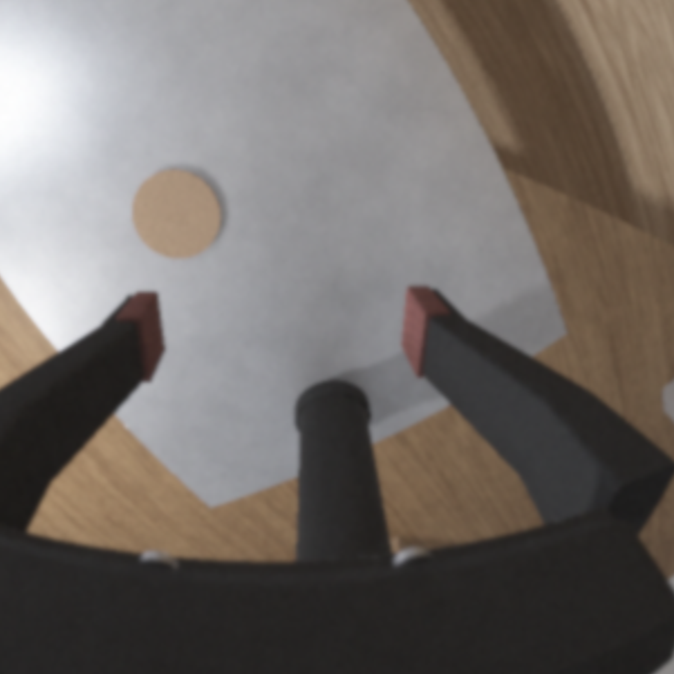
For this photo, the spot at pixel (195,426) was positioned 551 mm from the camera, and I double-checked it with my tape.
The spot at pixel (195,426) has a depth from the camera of 551 mm.
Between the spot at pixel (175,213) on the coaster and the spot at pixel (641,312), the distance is 1652 mm.
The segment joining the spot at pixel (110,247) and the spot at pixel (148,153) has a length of 111 mm.
